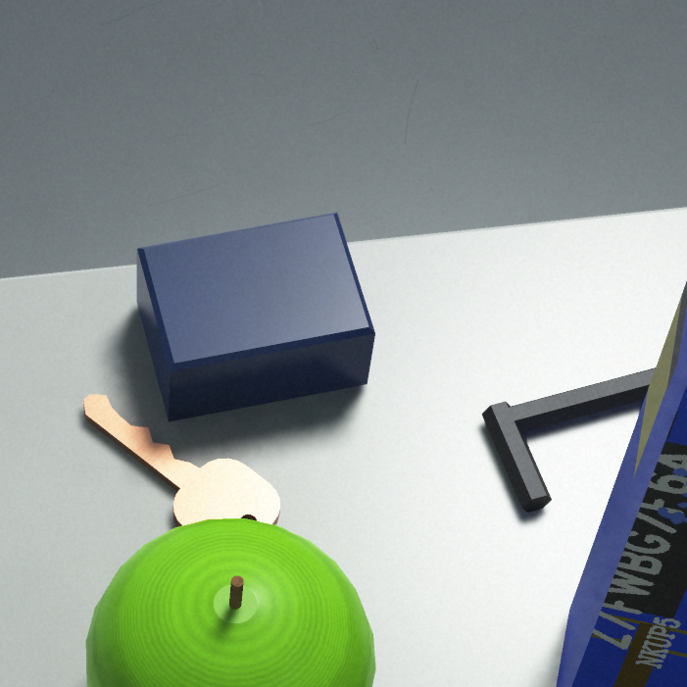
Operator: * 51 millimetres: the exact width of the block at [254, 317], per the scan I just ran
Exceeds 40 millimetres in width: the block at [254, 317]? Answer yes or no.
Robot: Yes
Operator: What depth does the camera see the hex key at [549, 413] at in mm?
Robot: 579
